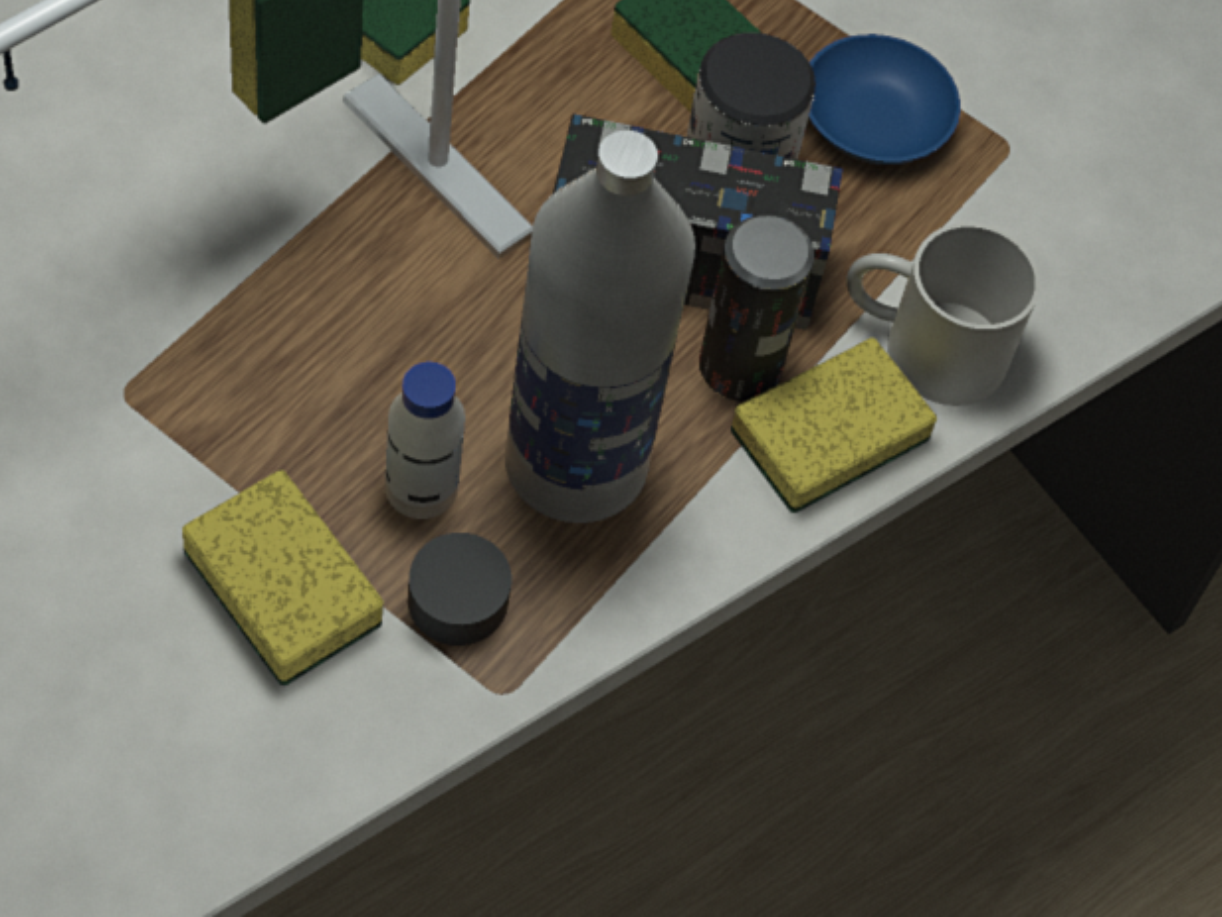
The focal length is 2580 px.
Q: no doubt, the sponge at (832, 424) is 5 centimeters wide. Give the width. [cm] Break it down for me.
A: Actual size ≈ 5.0 cm, as given
No estimate is needed, so the answer is 5.0 cm.
